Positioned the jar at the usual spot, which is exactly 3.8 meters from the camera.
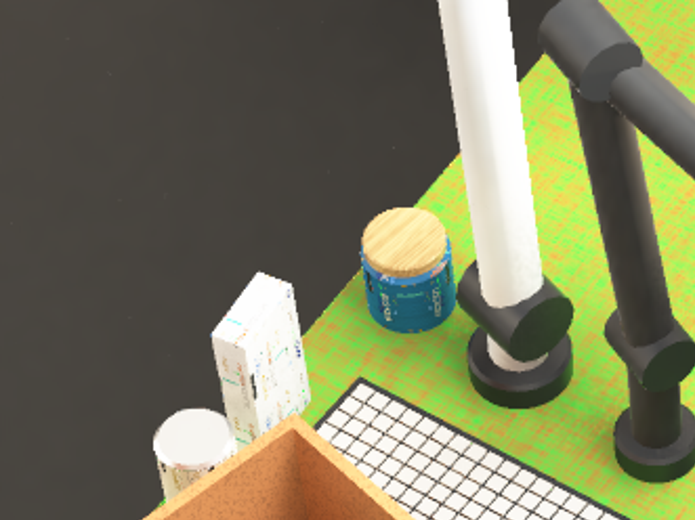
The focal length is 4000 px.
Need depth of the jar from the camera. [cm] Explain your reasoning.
Distance = 380.0 cm, as given
Answer: 380.0 cm
